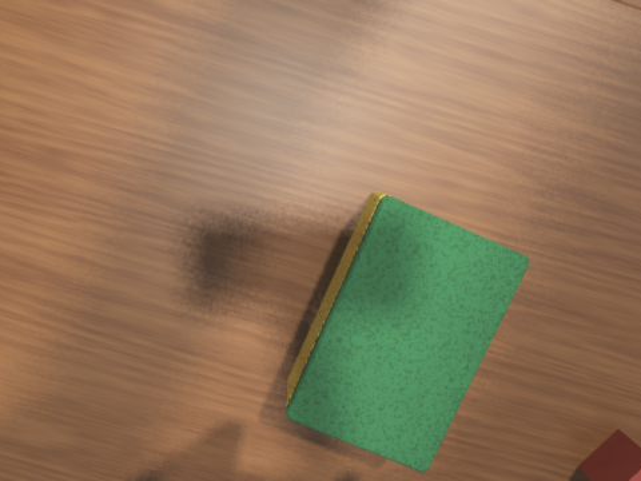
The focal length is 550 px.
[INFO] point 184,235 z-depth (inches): 8.9
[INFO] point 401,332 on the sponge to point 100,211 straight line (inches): 5.1
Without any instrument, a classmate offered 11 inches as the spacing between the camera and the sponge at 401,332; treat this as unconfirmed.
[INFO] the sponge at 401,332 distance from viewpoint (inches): 7.8
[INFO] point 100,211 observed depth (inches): 8.8
